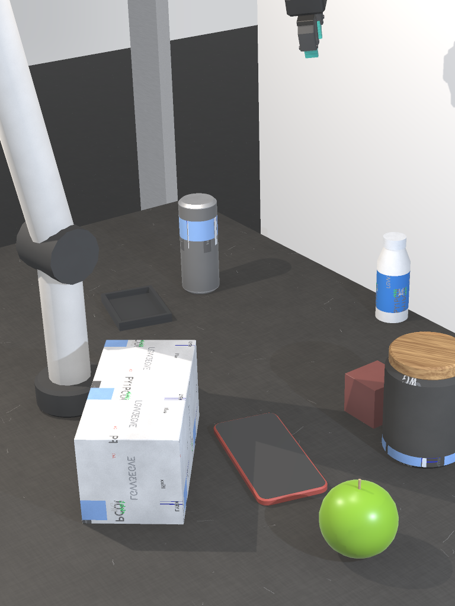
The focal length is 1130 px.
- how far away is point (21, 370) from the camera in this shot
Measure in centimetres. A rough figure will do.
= 141
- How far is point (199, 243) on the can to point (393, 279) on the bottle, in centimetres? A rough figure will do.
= 27
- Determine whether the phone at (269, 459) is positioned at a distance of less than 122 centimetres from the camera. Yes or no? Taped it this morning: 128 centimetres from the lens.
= no
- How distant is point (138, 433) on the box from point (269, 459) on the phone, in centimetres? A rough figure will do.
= 19
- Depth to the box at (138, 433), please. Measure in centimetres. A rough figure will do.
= 116
